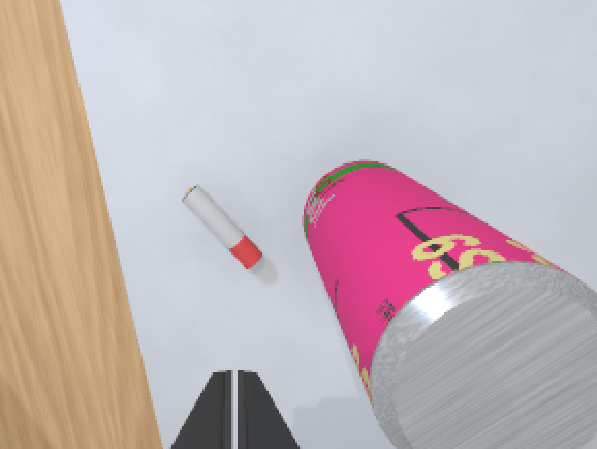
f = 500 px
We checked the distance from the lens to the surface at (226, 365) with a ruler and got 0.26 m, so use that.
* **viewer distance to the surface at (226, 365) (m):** 0.26
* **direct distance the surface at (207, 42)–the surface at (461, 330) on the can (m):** 0.164
